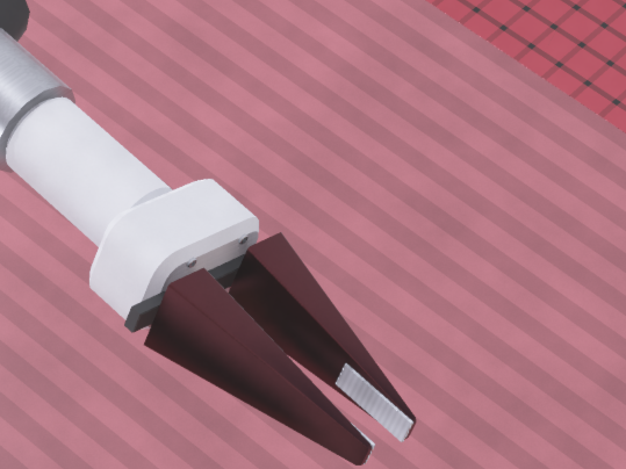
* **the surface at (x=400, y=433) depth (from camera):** 104.2 centimeters
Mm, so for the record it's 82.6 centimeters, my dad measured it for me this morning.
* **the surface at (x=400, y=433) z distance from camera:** 82.6 centimeters
